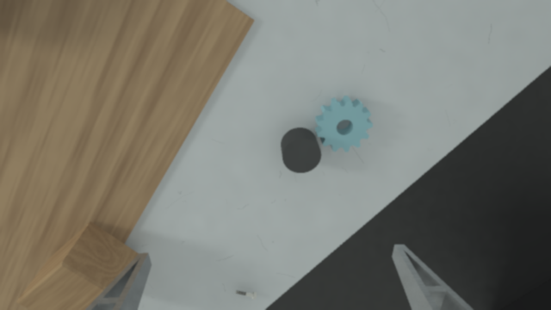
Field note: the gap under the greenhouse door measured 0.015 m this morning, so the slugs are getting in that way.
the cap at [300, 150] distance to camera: 0.21 m
